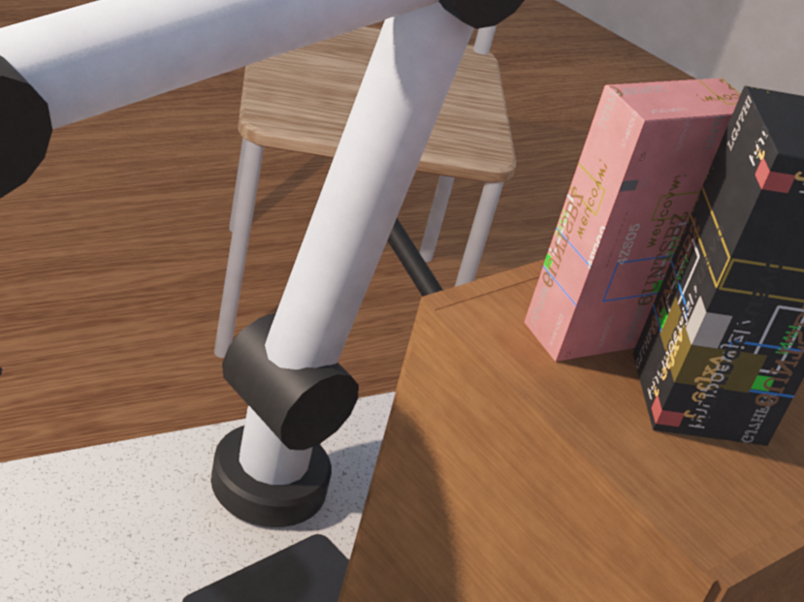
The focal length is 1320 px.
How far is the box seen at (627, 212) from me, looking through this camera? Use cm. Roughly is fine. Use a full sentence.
The range from the camera to the box seen at (627, 212) is 74 centimetres.
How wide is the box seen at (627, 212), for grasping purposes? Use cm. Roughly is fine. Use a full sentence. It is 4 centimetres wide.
The physical width of the box seen at (627, 212) comes out to 4 centimetres.
